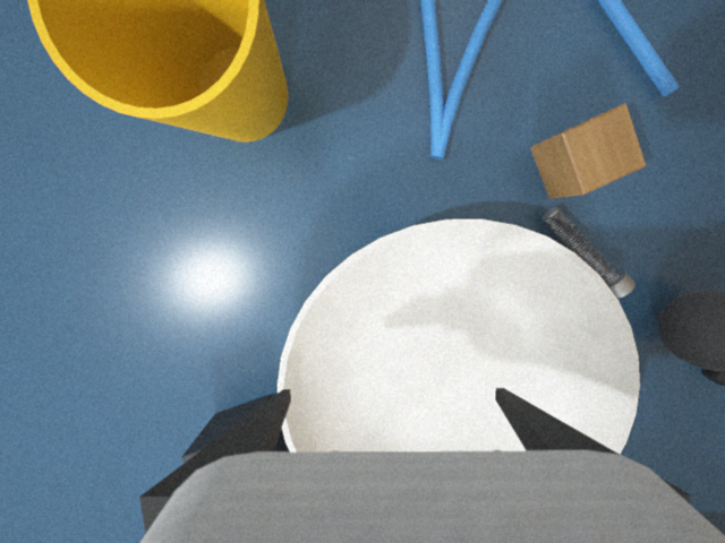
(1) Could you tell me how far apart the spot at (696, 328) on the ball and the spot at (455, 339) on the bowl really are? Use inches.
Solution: 4.6 inches
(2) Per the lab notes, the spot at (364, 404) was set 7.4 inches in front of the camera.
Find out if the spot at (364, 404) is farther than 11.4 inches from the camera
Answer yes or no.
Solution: no
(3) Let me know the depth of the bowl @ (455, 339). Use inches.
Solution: 7.2 inches
